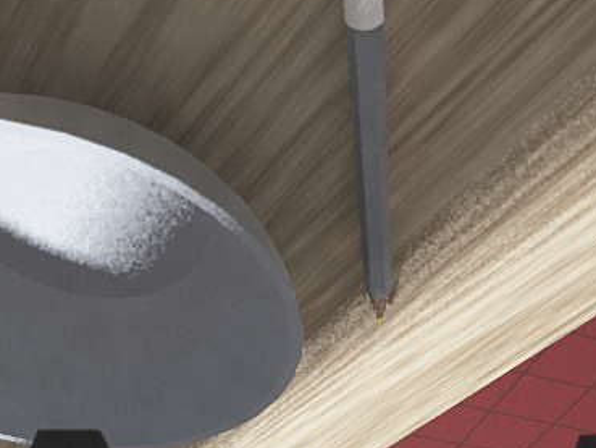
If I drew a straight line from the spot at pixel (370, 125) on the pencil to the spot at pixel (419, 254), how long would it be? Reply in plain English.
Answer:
roughly 5.8 cm
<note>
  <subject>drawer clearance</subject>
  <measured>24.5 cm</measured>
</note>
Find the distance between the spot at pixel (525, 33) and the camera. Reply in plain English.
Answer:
It's roughly 17.4 cm from the lens.
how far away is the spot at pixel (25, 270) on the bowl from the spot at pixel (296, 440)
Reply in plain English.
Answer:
Around 13.2 cm, point to point.
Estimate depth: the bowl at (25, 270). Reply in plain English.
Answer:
It's roughly 24.4 cm from the lens.
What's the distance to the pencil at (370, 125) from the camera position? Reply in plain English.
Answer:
18.7 cm from the camera.
